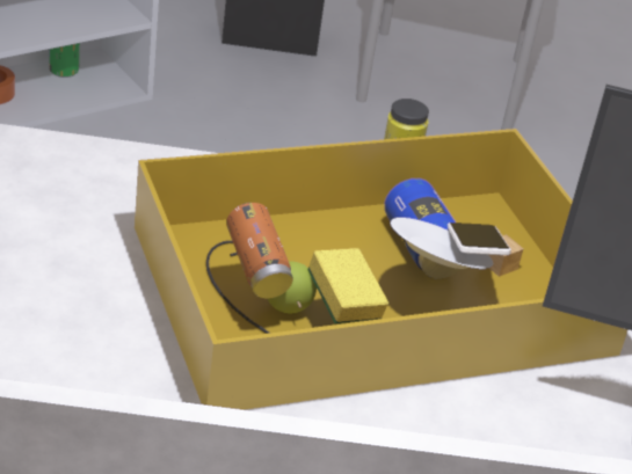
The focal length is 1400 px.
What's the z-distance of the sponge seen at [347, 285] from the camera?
Roughly 1.86 m
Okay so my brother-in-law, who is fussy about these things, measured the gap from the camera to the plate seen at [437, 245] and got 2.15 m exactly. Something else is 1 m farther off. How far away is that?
3.15 m
